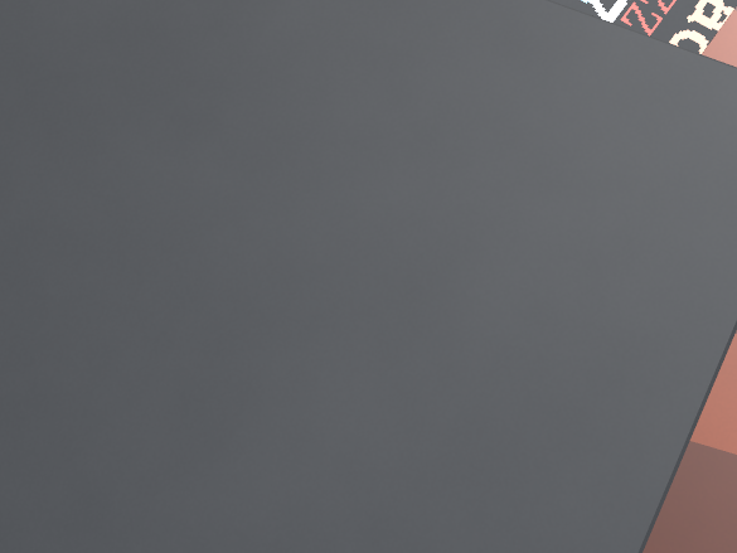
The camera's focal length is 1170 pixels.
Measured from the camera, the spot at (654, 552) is 27 centimetres away.
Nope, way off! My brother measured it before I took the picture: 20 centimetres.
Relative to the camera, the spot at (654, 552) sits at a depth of 20 centimetres.
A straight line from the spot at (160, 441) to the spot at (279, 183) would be 5 centimetres long.
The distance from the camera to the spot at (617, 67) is 19 centimetres.
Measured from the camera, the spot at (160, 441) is 18 centimetres away.
